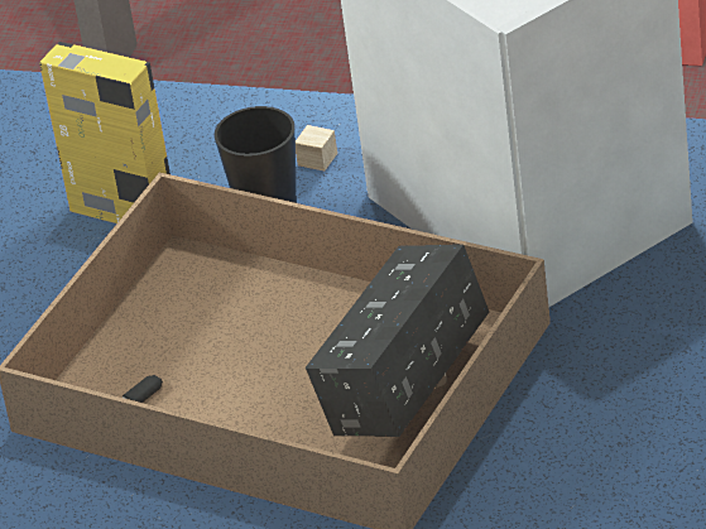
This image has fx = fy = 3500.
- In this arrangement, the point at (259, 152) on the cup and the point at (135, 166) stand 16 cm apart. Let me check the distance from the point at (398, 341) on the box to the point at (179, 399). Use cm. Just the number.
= 32
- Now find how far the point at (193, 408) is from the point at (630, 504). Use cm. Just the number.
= 55
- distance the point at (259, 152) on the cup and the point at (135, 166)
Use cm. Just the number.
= 16
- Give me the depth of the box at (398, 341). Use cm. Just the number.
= 402
